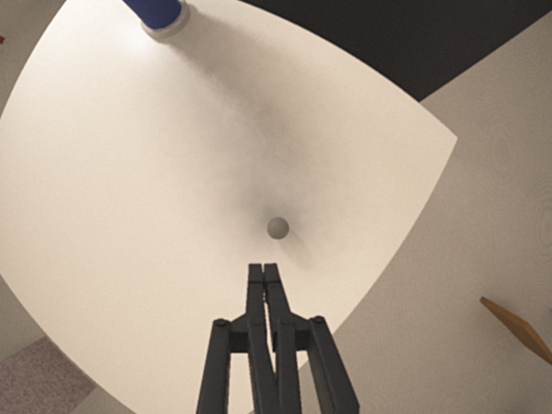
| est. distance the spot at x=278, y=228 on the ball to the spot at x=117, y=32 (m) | 0.46 |
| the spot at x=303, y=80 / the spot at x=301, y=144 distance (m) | 0.096 |
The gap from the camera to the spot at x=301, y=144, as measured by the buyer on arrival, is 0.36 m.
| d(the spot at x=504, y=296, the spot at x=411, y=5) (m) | 1.538 |
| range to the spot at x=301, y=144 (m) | 0.36 |
